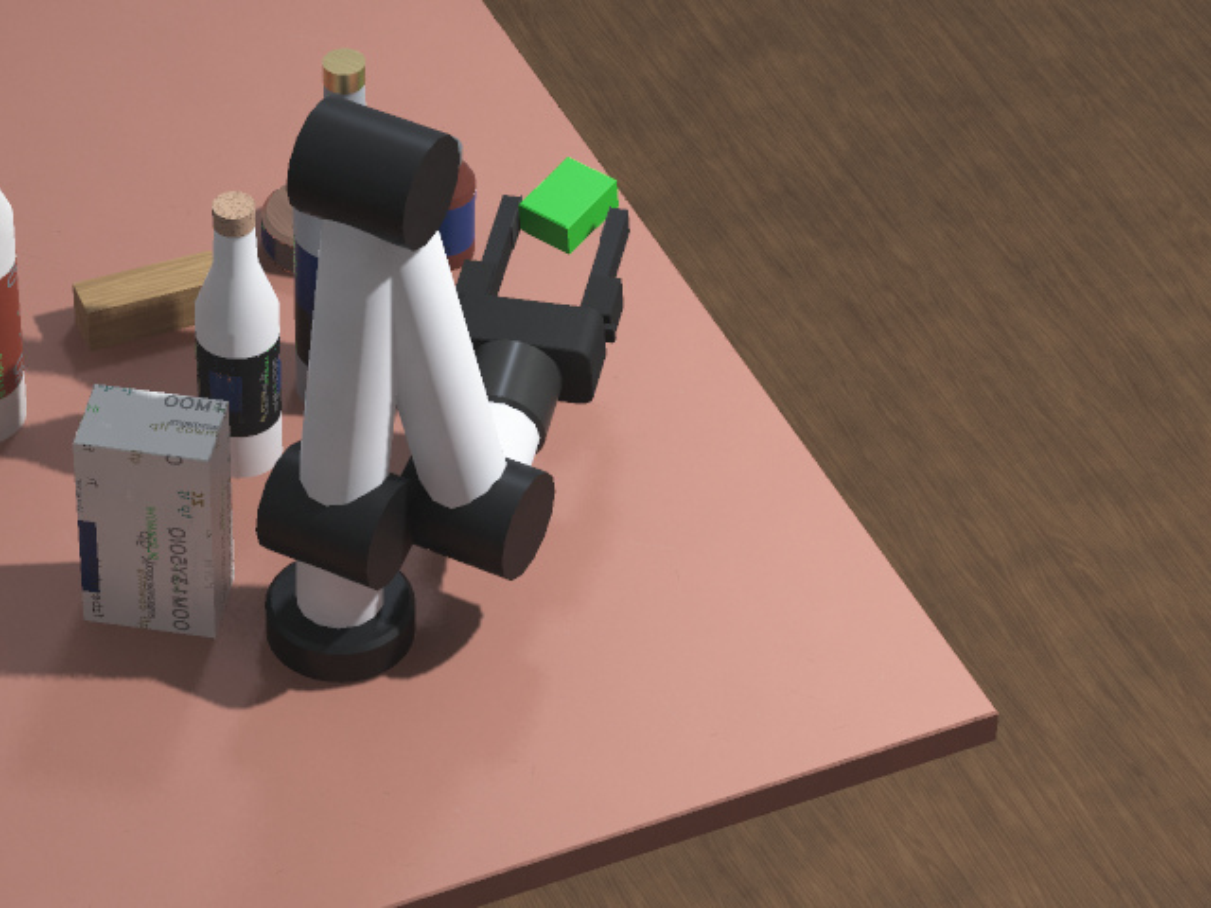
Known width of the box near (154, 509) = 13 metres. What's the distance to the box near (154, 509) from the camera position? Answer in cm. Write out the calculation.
13 metres can't be right, so I'll go by the picture.
Physical size ≈ 10.5 cm
Endpoints: (77, 513), (231, 508)
Apparent size = √((231 − 77)² + (513 − 508)²) = 154 px
Focal length ≈ 4830 px
Depth = focal length × physical size ÷ apparent size = 4830 × 10.5 ÷ 154 = 329.3 cm
